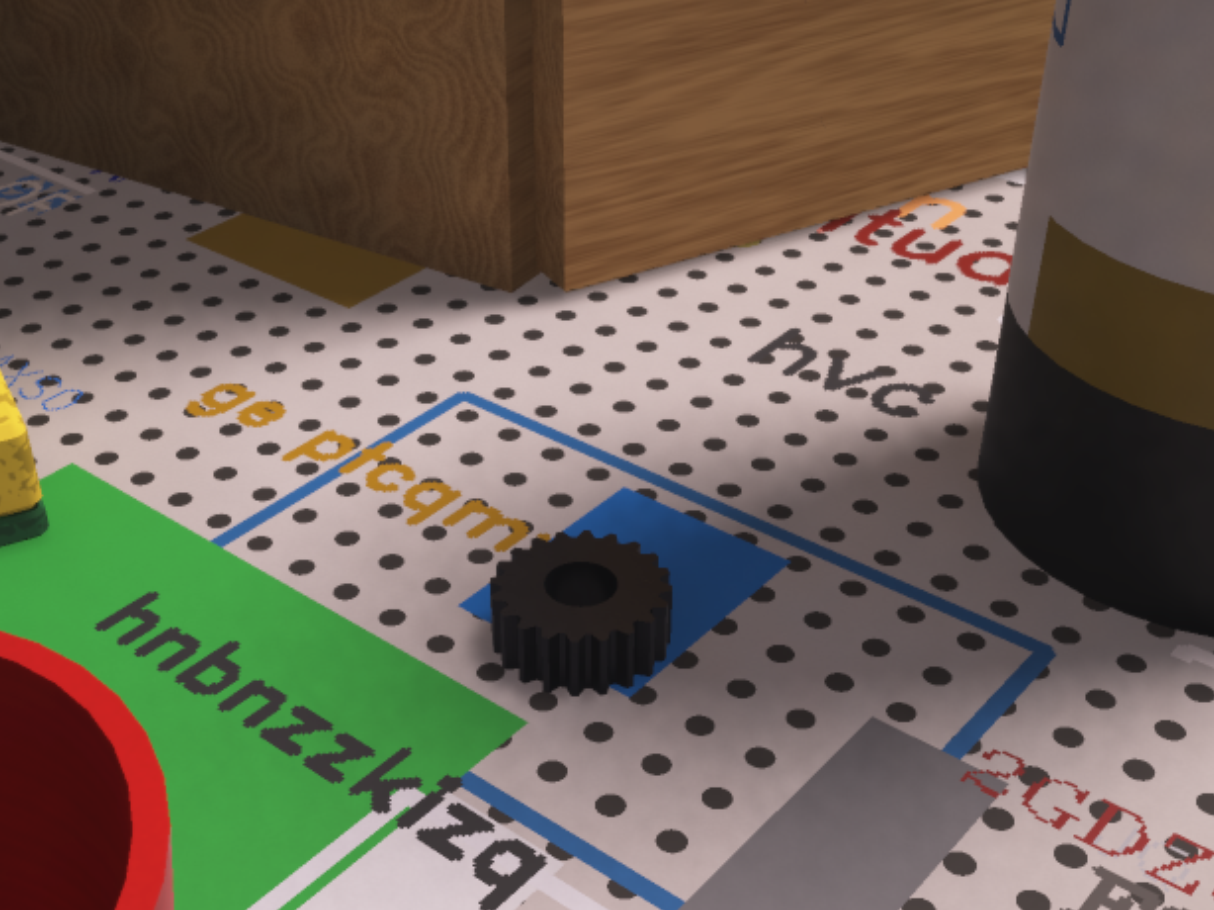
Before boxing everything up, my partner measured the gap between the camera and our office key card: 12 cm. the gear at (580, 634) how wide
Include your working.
Depth ≈ 27.5 cm
Endpoints: (491, 613), (671, 613)
Size in the image = 671 − 491 = 180 px
Focal length ≈ 1650 px
True size = depth × size in the image / focal length = 27.5 × 180 / 1650 = 3.0 cm
